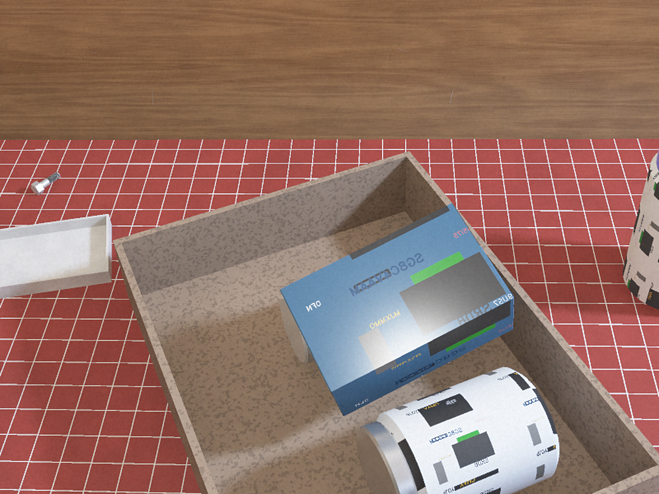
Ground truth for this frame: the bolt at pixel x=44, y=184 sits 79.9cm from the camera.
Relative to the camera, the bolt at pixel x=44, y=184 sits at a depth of 79.9cm.
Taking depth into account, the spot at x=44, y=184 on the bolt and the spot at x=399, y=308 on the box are 39.7cm apart.
